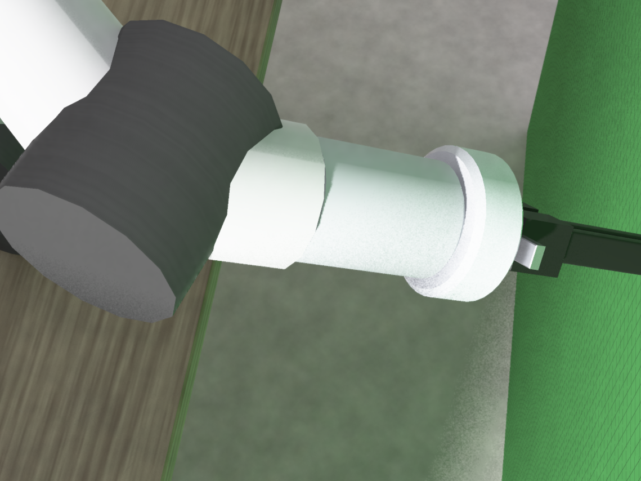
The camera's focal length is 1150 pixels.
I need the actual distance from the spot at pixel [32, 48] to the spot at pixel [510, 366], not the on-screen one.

The Euclidean distance from the spot at pixel [32, 48] to the spot at pixel [510, 366] measures 58.4 in.

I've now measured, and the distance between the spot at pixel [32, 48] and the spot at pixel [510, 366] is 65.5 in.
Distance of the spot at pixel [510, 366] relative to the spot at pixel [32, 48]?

Between the spot at pixel [32, 48] and the spot at pixel [510, 366], the distance is 65.5 in.

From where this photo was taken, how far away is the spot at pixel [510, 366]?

The spot at pixel [510, 366] sits 81.9 in from the camera.

